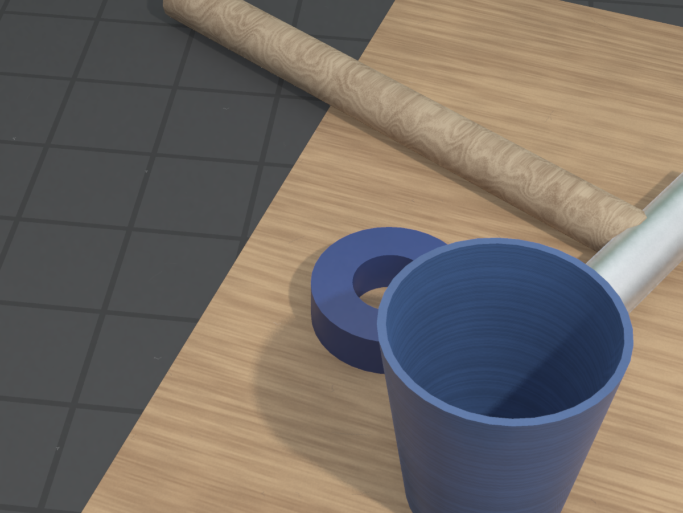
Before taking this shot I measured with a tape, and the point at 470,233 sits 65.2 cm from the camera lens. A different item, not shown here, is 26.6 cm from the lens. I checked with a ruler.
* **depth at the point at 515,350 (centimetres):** 54.6
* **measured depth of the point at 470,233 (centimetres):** 65.2
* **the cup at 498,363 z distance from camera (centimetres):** 55.2
